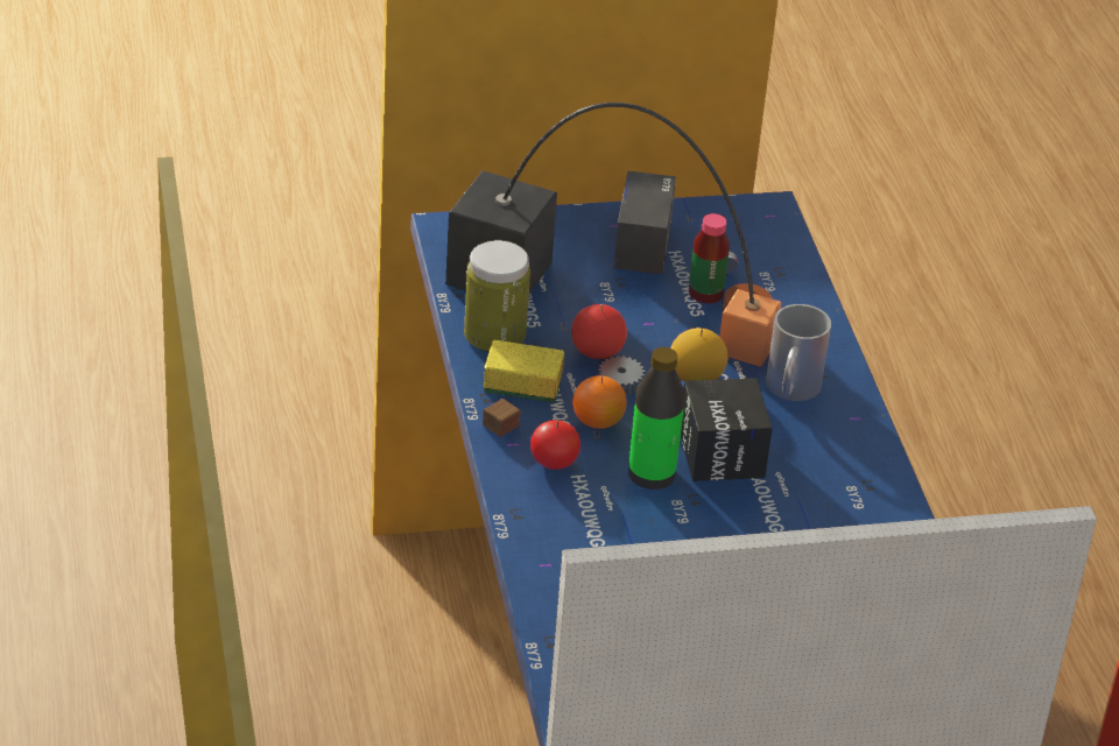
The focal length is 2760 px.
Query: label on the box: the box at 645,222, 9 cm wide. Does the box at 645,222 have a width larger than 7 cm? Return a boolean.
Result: true
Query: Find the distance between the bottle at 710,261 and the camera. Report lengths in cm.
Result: 489
